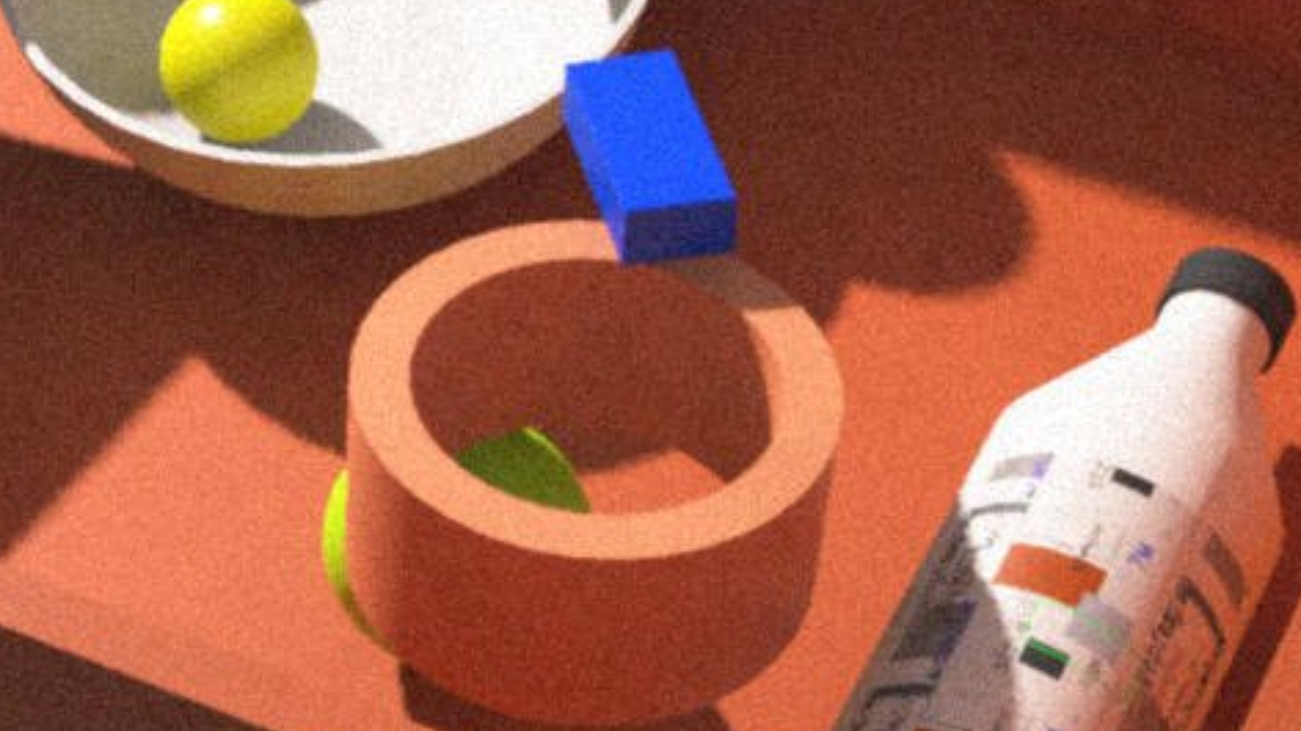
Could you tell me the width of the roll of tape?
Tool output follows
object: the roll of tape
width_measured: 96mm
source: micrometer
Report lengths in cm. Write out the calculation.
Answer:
Actual size ~ 9.6 cm, as given
So the width is 9.6 cm.
